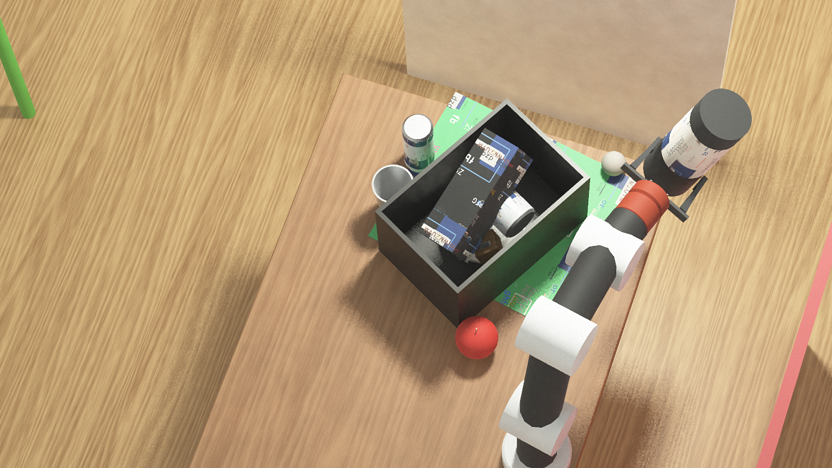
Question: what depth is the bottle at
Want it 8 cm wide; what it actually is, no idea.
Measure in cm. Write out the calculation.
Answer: True size: about 8.6 cm
Endpoints: (678, 122), (717, 161)
Size in pixels = sqrt((717 - 678)^2 + (161 - 122)^2) = 55 px
Focal length: about 2660 px
Depth = focal length * true size / size in pixels = 2660 * 8.6 / 55 = 415.9 cm
